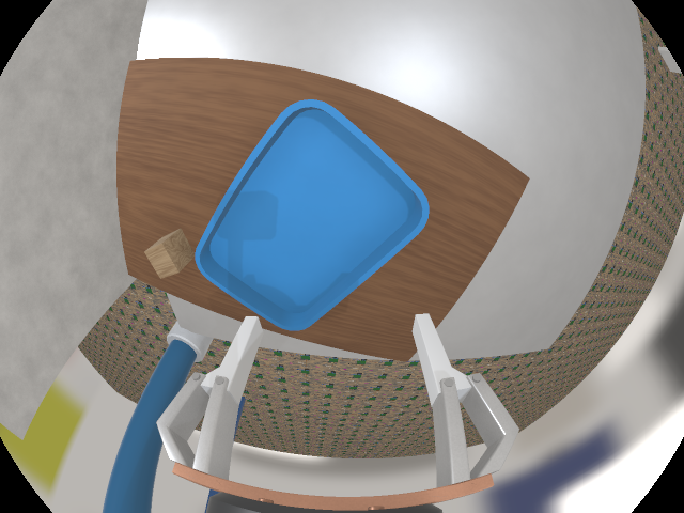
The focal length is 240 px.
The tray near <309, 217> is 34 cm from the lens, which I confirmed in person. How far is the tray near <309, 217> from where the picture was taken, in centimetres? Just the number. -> 34
